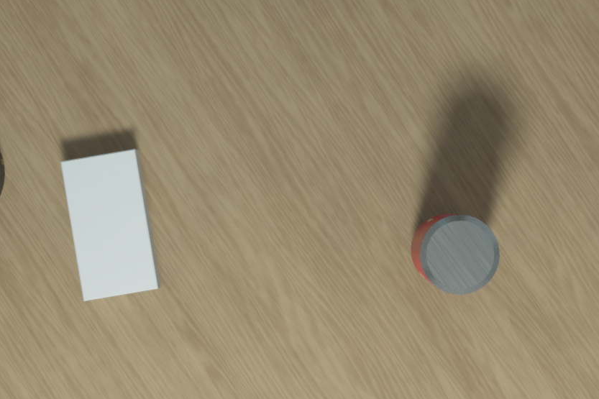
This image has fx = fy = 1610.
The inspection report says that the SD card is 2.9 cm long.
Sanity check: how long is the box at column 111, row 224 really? 10 cm
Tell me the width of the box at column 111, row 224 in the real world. 6 cm
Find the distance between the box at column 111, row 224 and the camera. 118 cm
